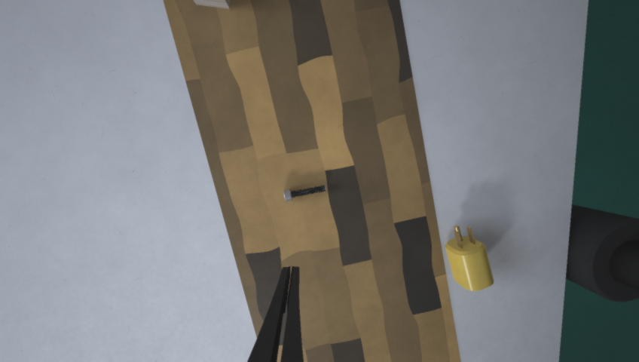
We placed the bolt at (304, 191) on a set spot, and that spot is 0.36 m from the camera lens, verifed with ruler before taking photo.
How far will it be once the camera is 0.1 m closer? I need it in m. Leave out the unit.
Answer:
0.26
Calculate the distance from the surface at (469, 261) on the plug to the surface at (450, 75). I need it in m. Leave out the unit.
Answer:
0.239
